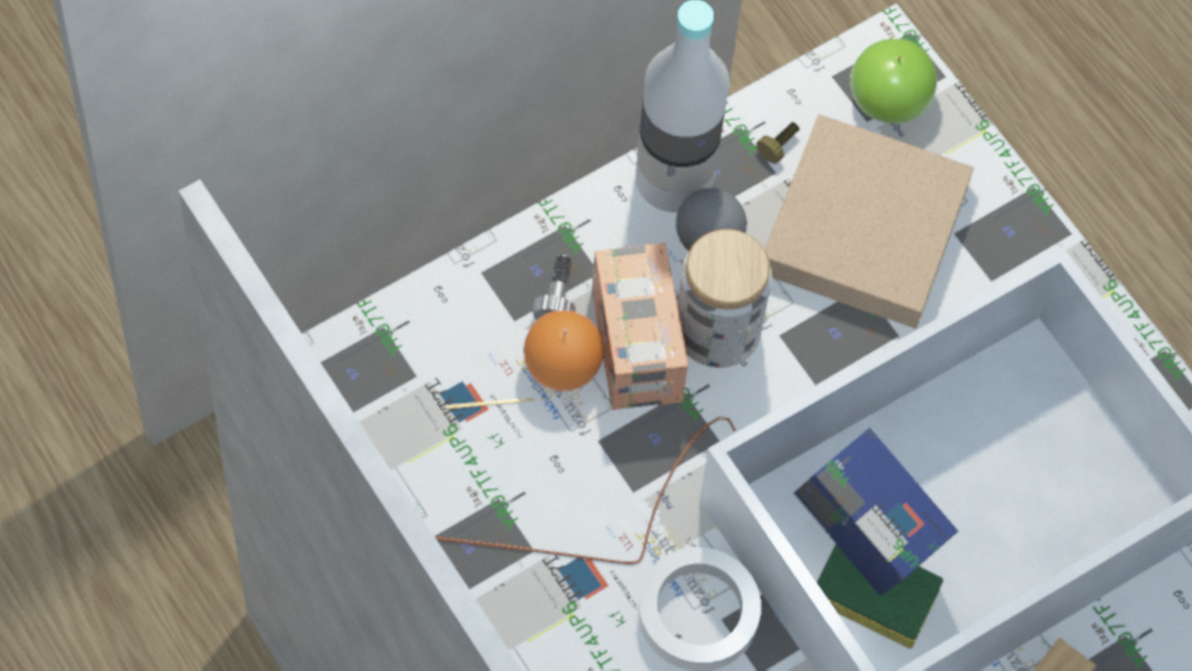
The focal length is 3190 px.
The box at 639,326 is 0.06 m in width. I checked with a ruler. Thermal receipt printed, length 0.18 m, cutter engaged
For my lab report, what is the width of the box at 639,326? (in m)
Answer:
0.06 m
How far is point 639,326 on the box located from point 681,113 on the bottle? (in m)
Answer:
~0.16 m
